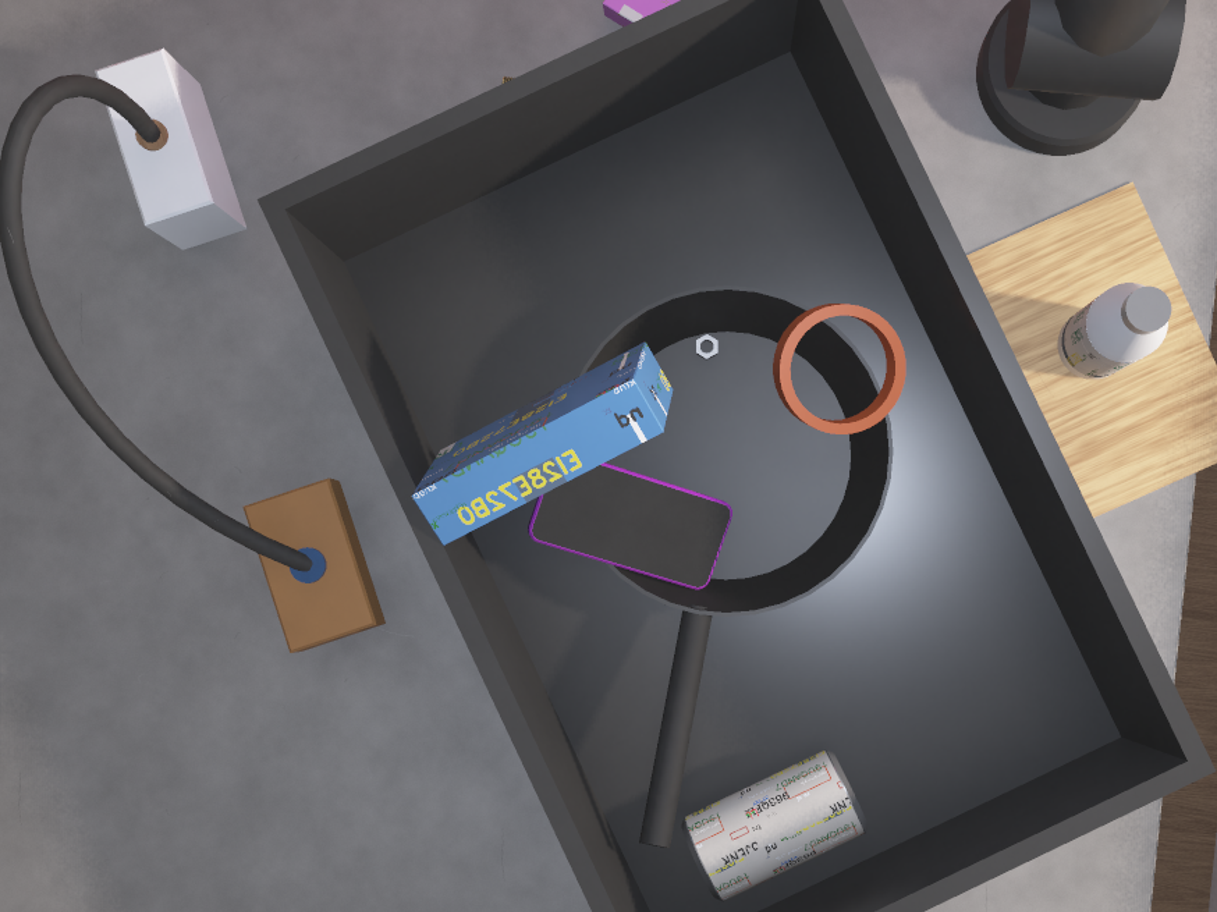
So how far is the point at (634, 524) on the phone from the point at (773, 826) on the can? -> 23.6 cm
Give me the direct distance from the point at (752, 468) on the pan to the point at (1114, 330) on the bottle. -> 28.3 cm
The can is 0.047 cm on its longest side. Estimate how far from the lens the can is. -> 112.7 cm
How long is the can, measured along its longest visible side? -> It looks closer to 12 cm, so I'd double-check that 0.047 cm.
